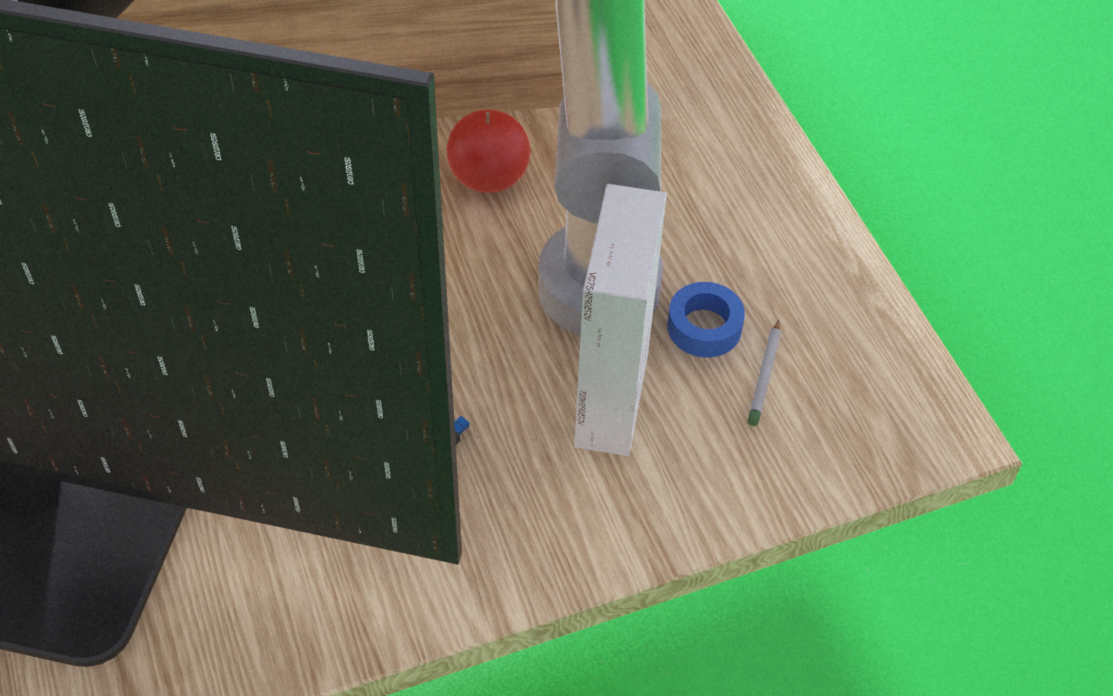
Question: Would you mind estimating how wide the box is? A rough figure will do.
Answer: 4 cm.

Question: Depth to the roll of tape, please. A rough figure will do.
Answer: 104 cm.

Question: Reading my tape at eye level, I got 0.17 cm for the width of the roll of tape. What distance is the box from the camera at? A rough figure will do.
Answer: 89 cm.

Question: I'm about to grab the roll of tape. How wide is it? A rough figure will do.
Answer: 0.17 cm can't be right. It looks like about 5 cm.

